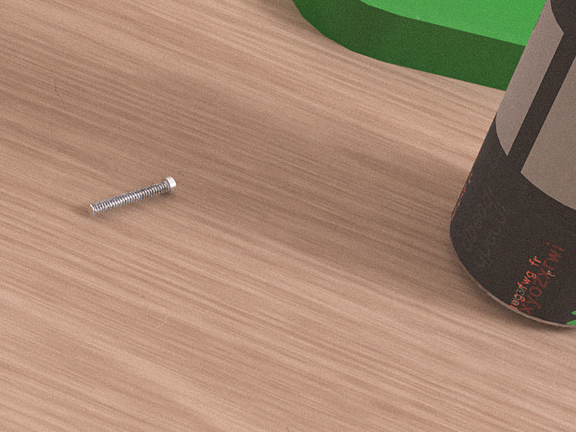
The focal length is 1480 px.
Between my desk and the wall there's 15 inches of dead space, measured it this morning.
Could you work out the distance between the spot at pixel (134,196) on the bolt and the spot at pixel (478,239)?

3.5 inches

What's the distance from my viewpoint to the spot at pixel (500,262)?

14.6 inches

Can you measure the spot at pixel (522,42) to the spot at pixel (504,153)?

3.5 inches

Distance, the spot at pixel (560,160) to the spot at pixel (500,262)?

1.4 inches

